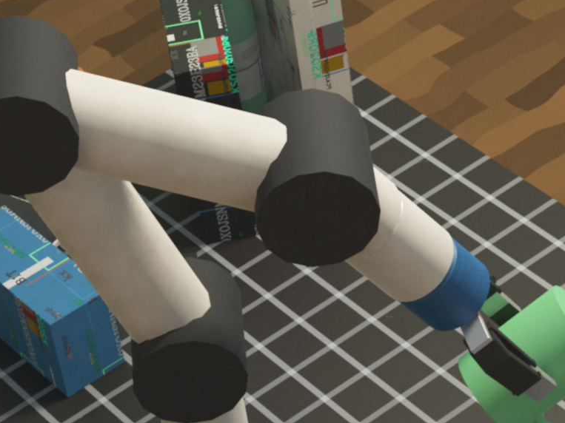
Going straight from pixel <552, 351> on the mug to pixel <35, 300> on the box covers 0.51m.
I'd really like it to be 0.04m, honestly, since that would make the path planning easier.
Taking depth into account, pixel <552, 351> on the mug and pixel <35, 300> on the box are 0.51m apart.
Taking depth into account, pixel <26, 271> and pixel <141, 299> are 0.35m apart.
